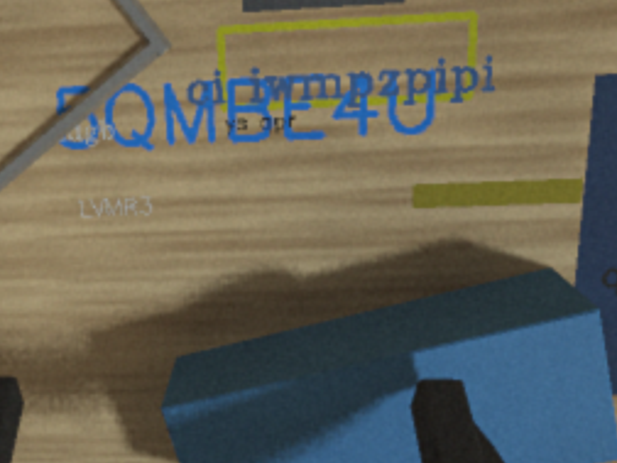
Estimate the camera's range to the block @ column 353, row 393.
Roughly 0.143 metres

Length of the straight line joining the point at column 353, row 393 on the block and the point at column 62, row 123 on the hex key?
Roughly 0.077 metres

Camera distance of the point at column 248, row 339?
Roughly 0.167 metres

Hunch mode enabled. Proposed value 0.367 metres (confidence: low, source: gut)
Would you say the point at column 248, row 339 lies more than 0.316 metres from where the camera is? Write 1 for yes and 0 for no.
0

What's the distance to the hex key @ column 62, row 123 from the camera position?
Roughly 0.151 metres

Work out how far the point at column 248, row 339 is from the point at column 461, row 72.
Roughly 0.069 metres

